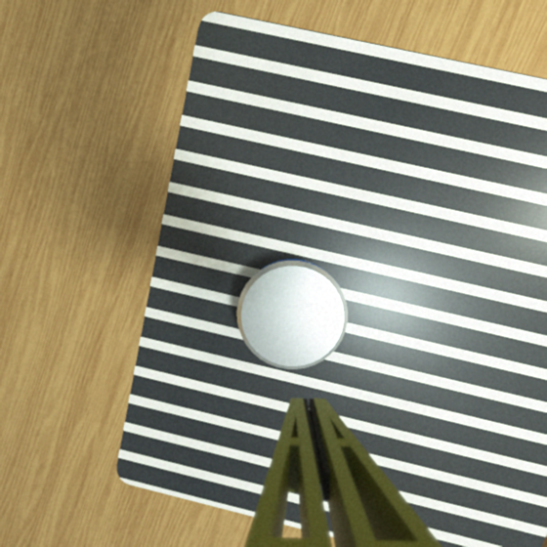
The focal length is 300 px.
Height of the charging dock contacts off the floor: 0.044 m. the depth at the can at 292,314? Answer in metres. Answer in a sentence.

It's about 0.227 m away.

